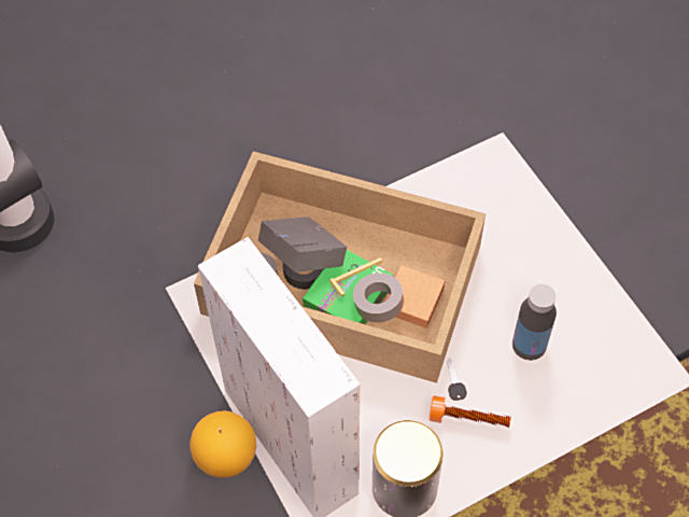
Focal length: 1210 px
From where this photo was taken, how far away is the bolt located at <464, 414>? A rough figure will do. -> 1.4 m
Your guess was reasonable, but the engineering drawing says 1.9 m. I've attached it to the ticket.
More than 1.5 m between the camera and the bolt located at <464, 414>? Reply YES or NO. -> YES
